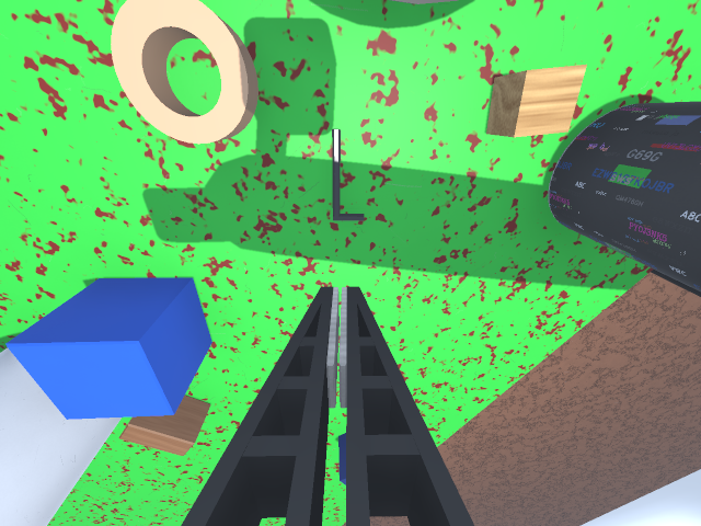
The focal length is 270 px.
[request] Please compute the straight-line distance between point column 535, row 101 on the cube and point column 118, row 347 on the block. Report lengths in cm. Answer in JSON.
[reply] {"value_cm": 23.1}
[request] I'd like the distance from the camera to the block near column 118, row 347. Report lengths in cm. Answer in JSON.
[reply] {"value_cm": 13.3}
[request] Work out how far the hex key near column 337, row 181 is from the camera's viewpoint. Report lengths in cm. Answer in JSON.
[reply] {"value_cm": 15.6}
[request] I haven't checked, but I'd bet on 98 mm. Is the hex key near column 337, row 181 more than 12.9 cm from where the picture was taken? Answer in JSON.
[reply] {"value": true}
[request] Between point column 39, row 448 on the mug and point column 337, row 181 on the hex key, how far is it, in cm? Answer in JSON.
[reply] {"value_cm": 22.5}
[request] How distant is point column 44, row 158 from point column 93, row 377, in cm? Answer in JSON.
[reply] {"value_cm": 12.1}
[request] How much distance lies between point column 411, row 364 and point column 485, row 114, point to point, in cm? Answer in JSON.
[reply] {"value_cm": 19.9}
